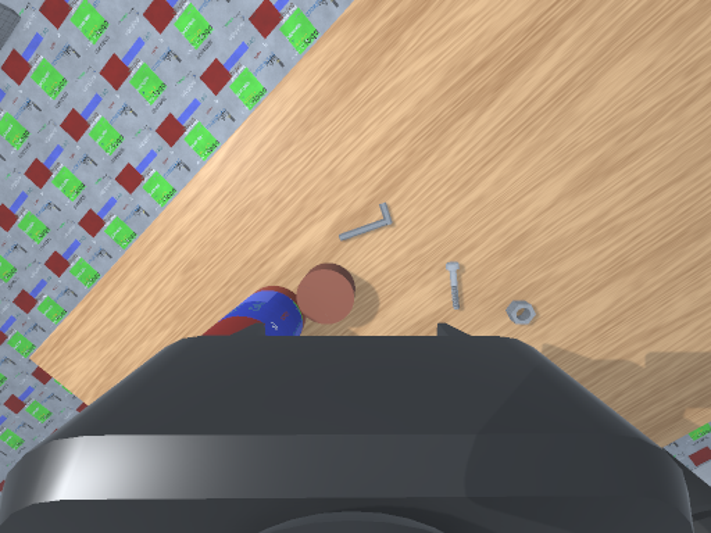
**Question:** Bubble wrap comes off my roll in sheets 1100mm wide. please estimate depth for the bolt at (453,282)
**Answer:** 242mm

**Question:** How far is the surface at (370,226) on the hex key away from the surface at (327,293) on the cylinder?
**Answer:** 69mm

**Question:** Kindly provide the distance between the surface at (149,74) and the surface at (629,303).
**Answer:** 1536mm

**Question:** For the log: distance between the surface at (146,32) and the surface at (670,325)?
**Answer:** 1621mm

